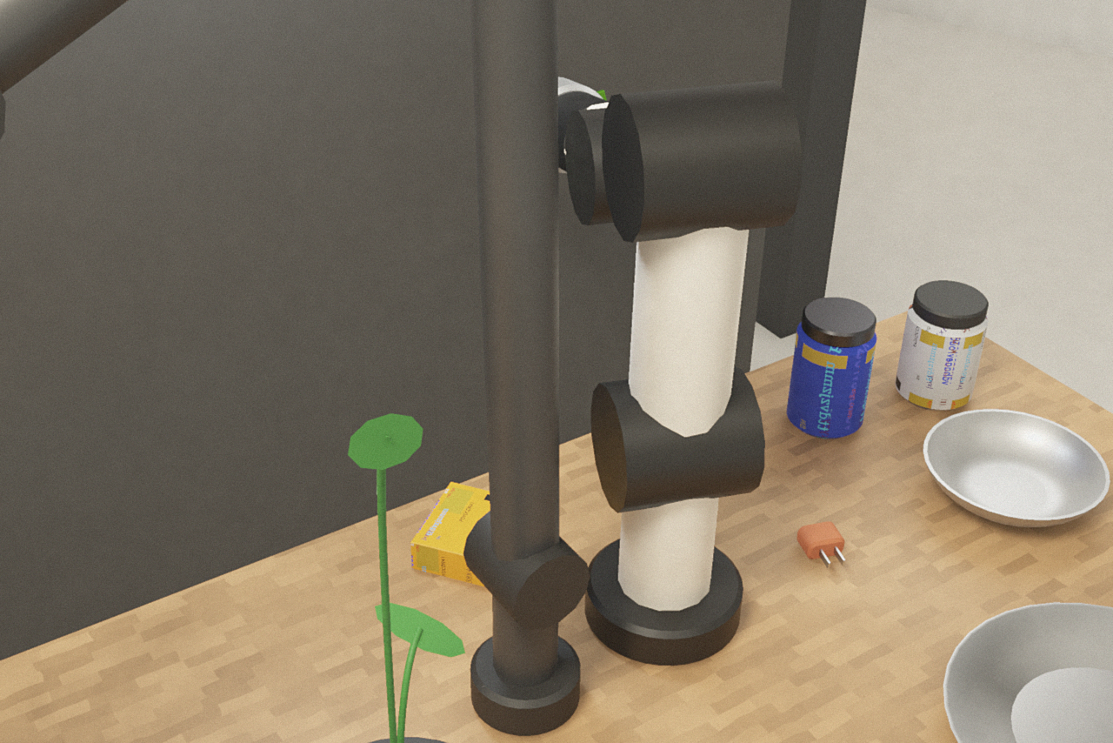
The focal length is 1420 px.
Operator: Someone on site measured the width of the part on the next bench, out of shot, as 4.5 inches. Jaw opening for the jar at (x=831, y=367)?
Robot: 2.7 inches.
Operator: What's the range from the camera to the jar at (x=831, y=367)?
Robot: 48.2 inches.
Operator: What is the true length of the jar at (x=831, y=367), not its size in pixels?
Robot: 4.9 inches.
